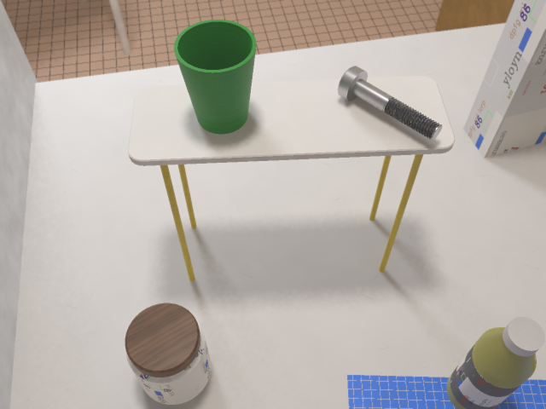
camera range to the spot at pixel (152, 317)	21.2in
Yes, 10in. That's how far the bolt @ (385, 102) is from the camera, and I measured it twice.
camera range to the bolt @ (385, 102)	10in
